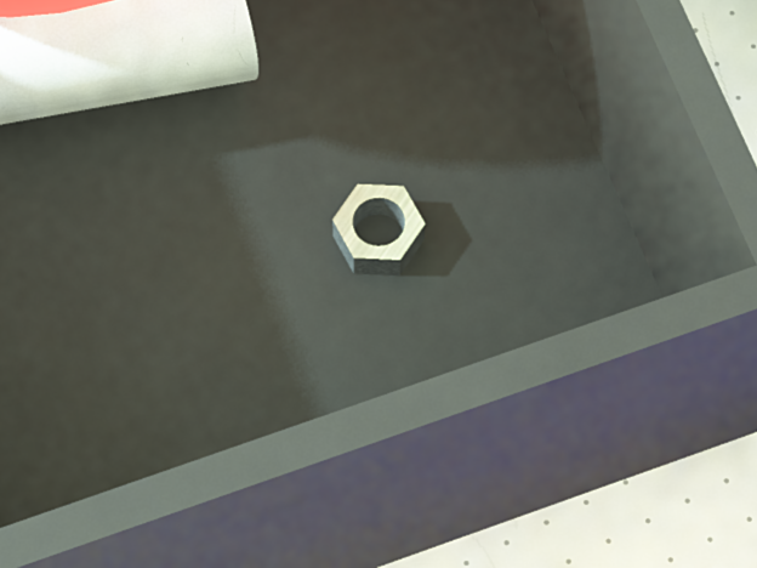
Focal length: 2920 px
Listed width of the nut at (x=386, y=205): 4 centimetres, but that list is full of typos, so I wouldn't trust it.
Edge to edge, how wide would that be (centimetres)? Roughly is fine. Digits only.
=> 3
